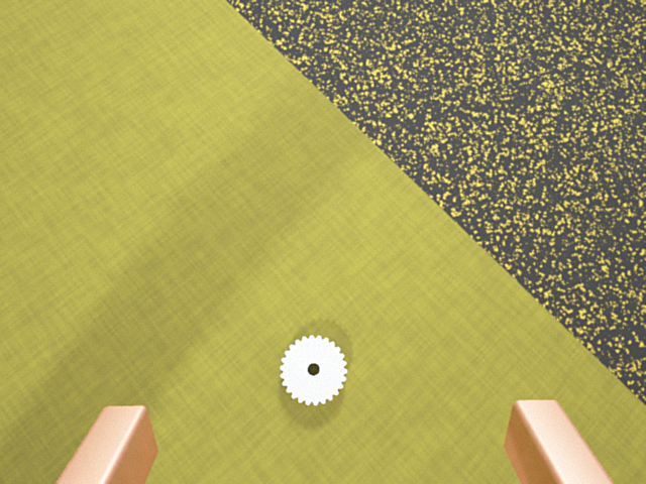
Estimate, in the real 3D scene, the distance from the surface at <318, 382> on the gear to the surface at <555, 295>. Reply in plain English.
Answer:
~40.7 inches
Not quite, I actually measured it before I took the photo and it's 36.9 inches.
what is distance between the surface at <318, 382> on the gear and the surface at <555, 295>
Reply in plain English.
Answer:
It's 36.9 inches.
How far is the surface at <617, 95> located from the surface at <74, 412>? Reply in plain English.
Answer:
I get 59.9 inches.
